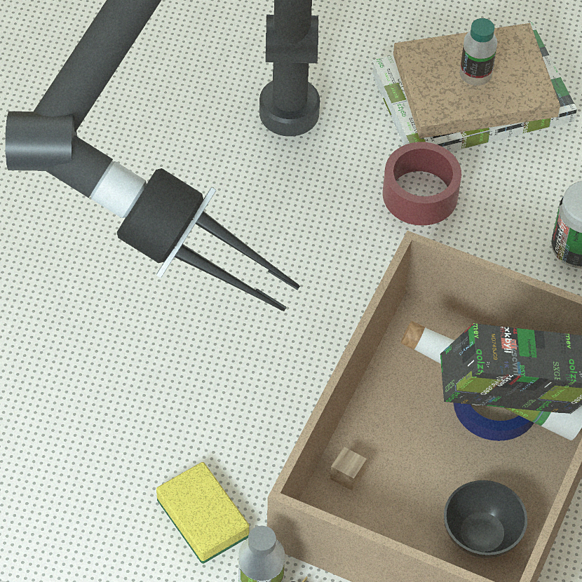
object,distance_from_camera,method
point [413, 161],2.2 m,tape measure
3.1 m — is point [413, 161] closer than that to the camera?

yes

